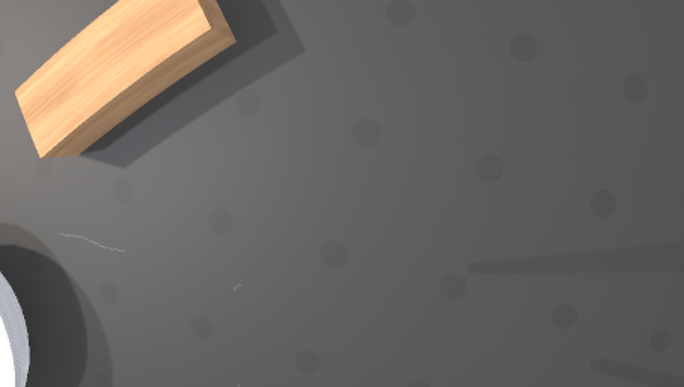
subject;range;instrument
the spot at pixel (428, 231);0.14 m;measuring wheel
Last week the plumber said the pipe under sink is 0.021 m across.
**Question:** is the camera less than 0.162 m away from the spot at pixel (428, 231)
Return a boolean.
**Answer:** true

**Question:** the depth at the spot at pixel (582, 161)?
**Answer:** approximately 0.132 m

